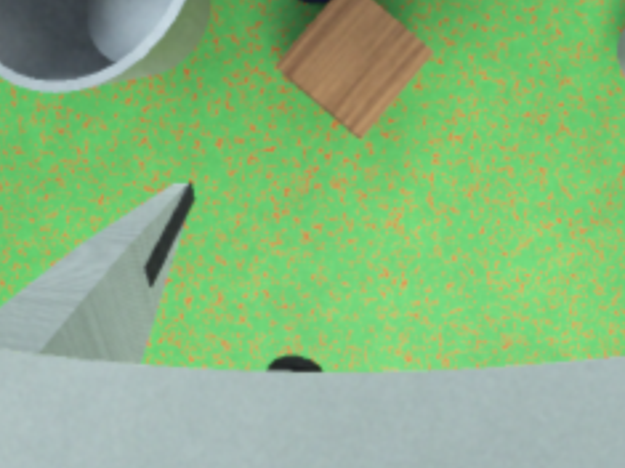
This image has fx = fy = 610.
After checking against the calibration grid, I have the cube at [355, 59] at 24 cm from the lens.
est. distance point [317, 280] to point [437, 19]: 14.3 cm
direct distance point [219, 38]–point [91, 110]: 7.6 cm
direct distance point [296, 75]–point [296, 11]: 6 cm
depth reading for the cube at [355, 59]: 24 cm
